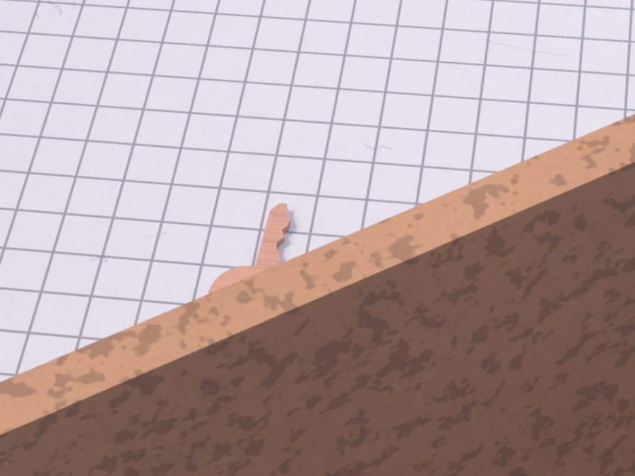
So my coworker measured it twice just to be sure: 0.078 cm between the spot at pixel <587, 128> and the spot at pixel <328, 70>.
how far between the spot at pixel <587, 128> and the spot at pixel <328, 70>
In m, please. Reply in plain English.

That 0.078 cm doesn't fit this picture. I'd estimate 0.078 m.

